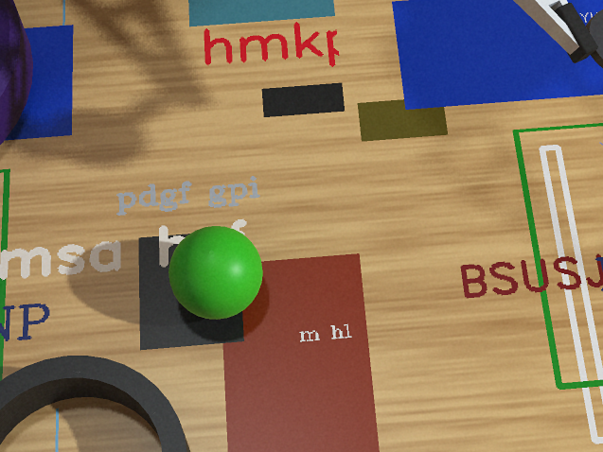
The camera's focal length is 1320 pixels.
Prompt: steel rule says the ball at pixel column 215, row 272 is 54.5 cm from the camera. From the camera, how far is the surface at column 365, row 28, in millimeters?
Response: It's 642 mm away.

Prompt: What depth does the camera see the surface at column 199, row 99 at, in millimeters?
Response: 627 mm.

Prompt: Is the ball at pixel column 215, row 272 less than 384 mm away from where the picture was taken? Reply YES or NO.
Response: NO.

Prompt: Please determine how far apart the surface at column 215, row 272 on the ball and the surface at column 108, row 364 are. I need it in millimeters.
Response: 57 mm

